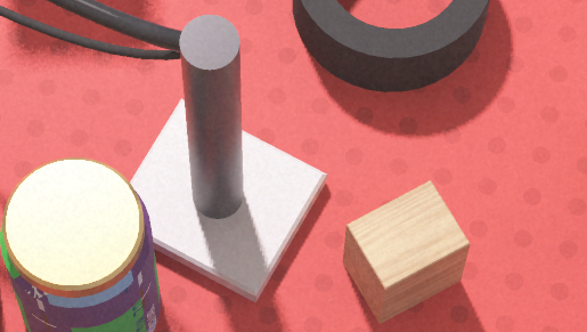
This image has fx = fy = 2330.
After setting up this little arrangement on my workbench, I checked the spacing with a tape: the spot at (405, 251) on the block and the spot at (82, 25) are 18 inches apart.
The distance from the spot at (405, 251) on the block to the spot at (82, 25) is 18 inches.
